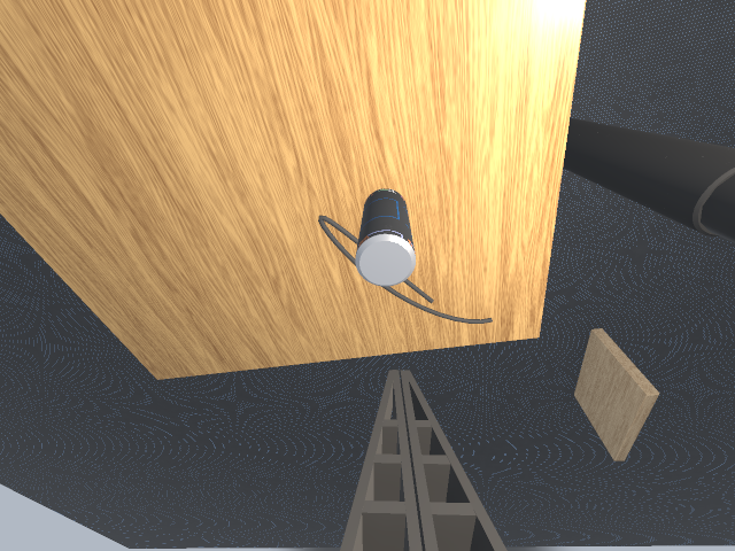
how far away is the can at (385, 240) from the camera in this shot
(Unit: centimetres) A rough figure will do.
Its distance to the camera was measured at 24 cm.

24 cm

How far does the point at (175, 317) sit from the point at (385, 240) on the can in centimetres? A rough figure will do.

43 cm

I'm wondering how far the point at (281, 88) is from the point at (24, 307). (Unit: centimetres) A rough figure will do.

225 cm

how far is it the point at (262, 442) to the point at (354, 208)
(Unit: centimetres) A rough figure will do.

251 cm

